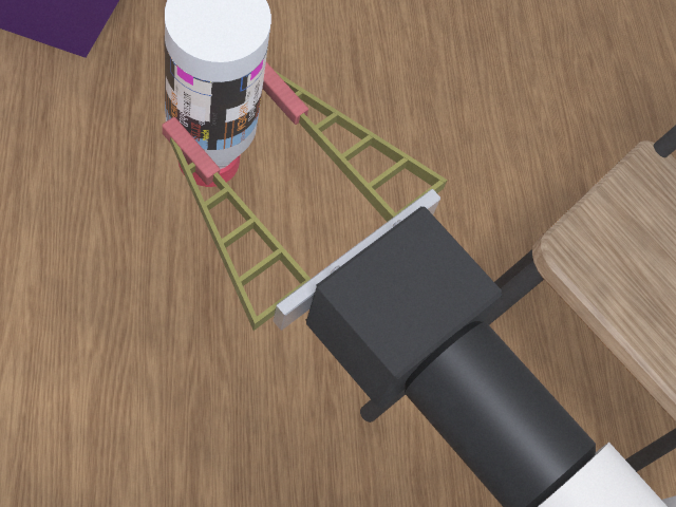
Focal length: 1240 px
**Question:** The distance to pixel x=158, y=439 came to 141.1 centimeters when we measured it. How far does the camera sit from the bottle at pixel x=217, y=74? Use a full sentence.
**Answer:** The z-distance from the camera to the bottle at pixel x=217, y=74 is 41.4 centimeters.

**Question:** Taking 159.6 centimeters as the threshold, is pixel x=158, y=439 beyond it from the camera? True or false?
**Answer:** false

